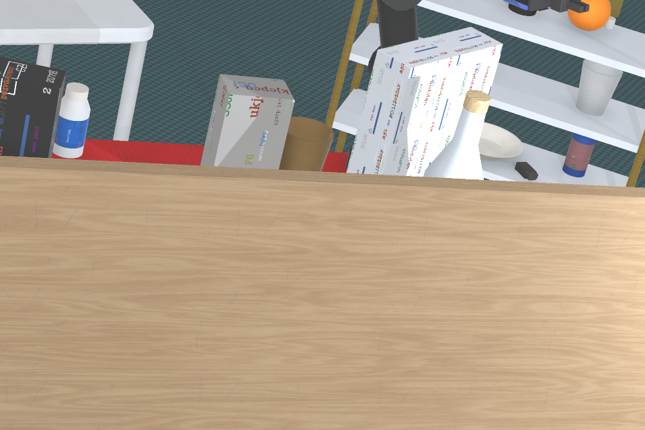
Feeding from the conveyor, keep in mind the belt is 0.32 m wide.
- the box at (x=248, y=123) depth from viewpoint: 2.5 m.
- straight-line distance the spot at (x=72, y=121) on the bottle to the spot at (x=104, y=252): 0.85 m.
